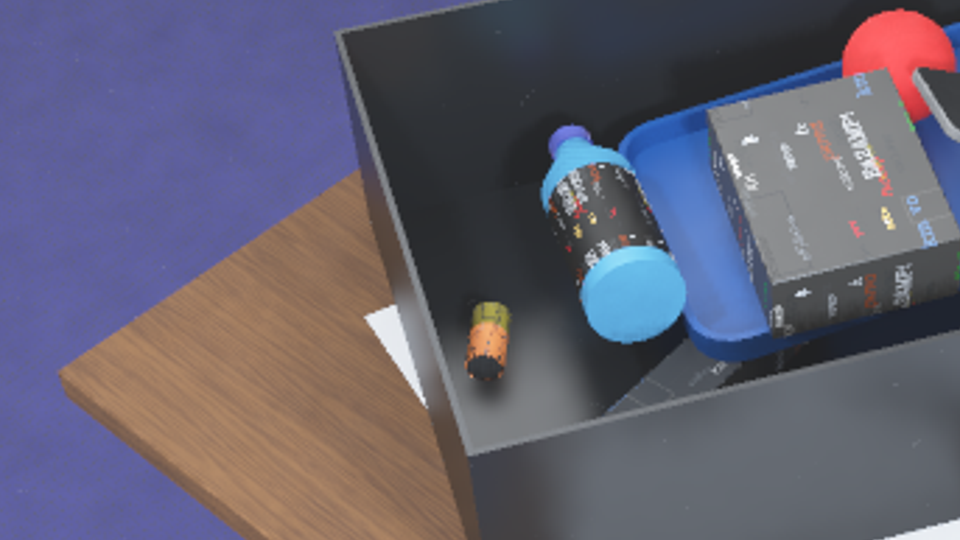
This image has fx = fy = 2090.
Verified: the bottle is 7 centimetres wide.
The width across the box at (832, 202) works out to 14 centimetres.
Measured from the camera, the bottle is 143 centimetres away.
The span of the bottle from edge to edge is 7 centimetres.
